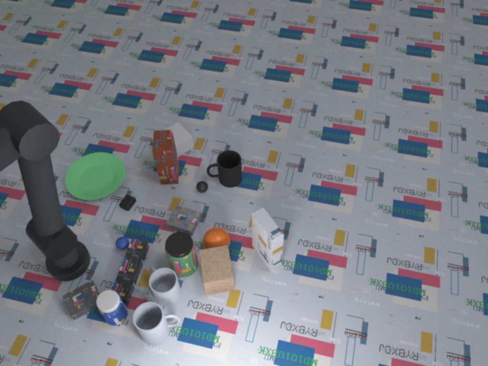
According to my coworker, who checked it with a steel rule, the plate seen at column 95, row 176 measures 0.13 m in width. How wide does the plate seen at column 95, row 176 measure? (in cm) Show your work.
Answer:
True span = 13.0 cm (given)
Answer: 13.0 cm
